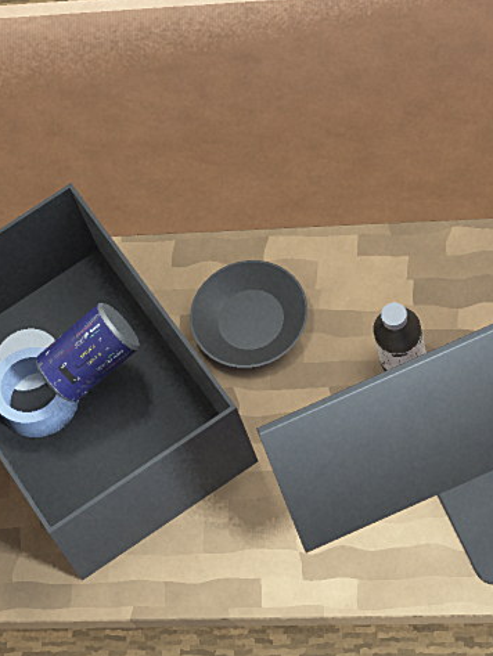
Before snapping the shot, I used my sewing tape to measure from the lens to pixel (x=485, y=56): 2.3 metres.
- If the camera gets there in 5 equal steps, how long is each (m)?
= 0.46
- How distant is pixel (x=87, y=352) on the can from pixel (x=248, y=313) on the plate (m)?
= 0.2
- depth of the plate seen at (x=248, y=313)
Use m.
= 2.18
